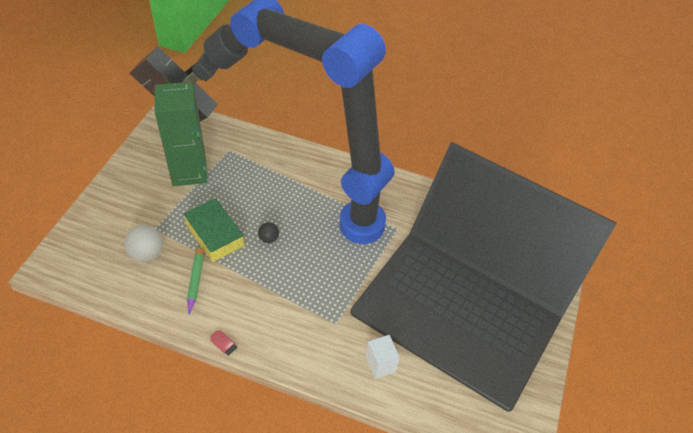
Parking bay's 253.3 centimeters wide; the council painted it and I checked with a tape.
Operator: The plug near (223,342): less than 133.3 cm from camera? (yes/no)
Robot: yes
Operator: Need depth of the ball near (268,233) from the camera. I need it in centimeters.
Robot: Looks like 121.5 cm.
